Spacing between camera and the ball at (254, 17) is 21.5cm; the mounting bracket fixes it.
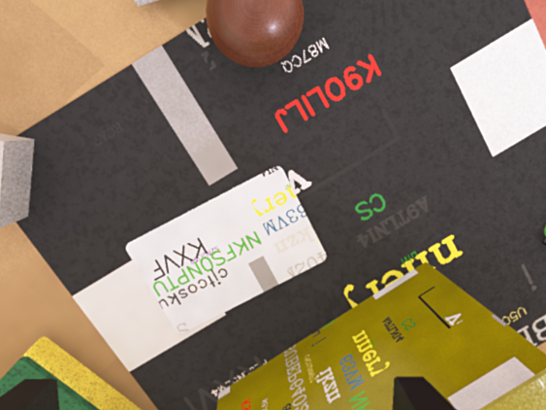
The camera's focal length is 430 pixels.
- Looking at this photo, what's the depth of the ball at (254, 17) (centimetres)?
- 21.5cm
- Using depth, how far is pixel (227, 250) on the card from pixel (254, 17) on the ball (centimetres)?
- 14.4cm
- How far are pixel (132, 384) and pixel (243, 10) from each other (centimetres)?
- 25.4cm
